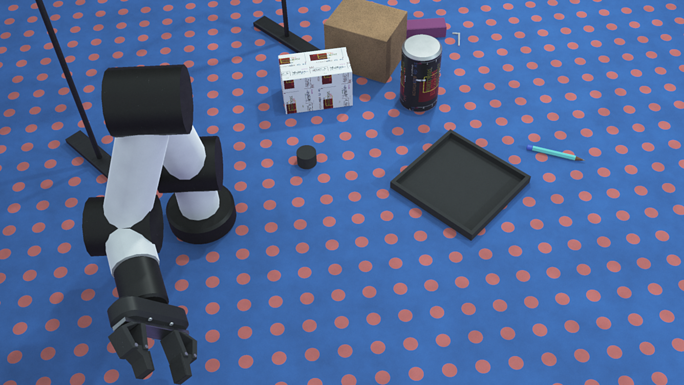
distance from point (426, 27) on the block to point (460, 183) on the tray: 37 cm
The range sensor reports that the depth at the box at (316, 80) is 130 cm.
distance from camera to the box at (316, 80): 130 cm
